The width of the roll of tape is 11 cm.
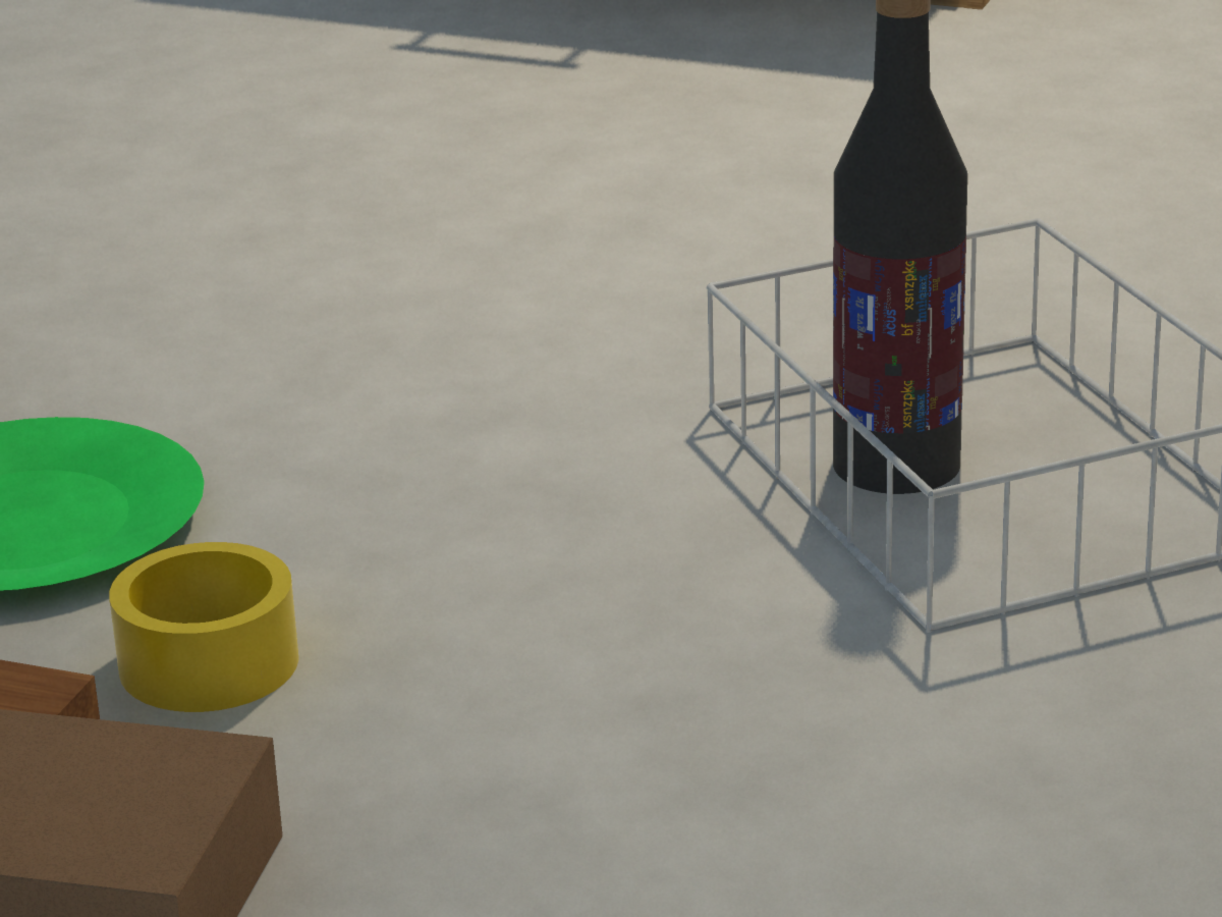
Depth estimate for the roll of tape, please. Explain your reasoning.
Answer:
True size: about 11.0 cm (from the question)
Edge pixels: (114, 636), (294, 618)
Size in the image = sqrt((294 - 114)^2 + (636 - 618)^2) = 181 px
Focal length: about 3010 px
Distance from the camera = focal length * true size / size in the image = 3010 * 11.0 / 181 = 182.9 cm
